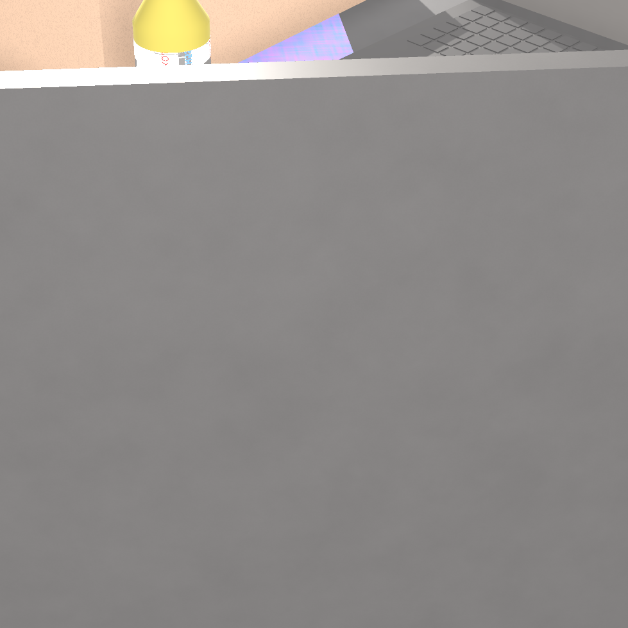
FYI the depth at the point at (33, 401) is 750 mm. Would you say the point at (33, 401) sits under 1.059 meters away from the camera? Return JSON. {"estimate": true}
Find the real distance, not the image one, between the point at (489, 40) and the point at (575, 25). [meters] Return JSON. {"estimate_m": 0.081}
